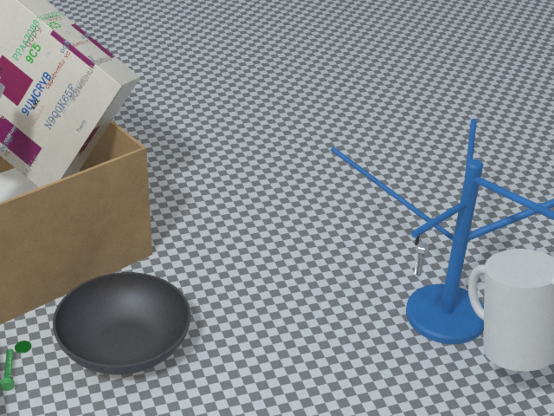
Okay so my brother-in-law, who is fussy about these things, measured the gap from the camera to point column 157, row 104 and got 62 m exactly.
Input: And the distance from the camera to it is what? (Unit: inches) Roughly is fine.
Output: 62 m can't be right. It looks like about 62 in.
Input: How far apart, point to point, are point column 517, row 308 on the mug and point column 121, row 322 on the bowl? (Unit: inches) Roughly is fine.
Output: 19 in
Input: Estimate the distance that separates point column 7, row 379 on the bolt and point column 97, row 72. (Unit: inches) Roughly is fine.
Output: 15 in
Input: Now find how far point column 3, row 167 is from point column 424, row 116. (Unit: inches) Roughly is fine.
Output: 27 in
